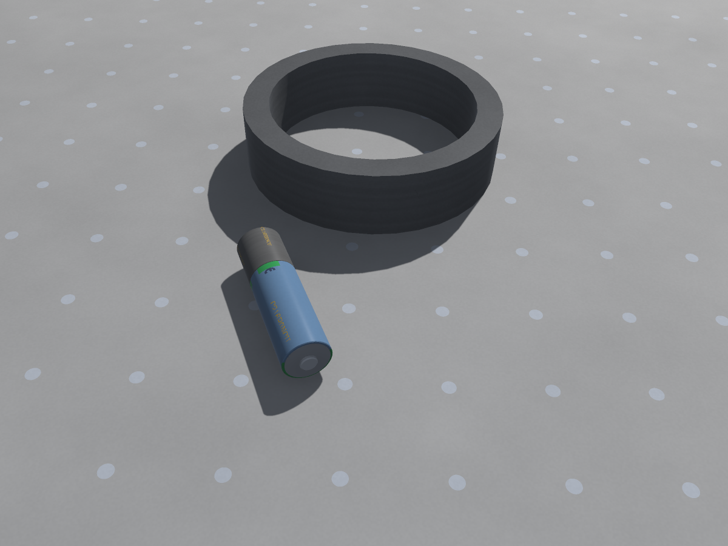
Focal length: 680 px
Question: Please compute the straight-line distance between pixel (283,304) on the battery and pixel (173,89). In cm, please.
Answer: That's roughly 15.6 centimetres.

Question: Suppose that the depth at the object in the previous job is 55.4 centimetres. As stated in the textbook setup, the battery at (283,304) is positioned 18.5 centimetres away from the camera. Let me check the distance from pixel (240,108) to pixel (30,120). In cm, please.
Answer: I get 8.5 centimetres.

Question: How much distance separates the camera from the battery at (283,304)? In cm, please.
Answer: That's 18.5 centimetres.

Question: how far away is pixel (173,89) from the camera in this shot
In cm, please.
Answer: It's 29.7 centimetres away.

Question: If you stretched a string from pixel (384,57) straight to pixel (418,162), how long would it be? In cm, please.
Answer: 7.7 centimetres

